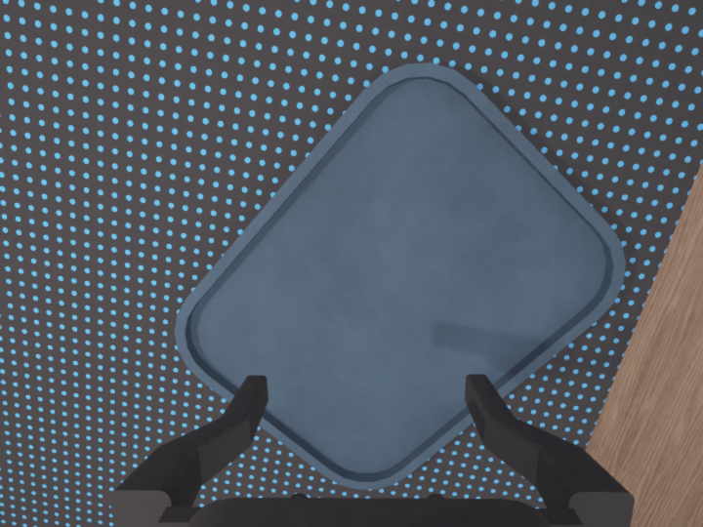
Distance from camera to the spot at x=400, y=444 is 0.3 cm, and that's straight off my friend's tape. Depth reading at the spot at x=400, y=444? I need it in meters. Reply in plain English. That 0.3 cm doesn't fit this picture. I'd estimate 0.301 m.
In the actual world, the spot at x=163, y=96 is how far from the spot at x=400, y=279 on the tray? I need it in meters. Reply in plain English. I'd say 0.177 m.
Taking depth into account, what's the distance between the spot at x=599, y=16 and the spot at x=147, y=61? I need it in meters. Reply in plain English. It's about 0.246 m.
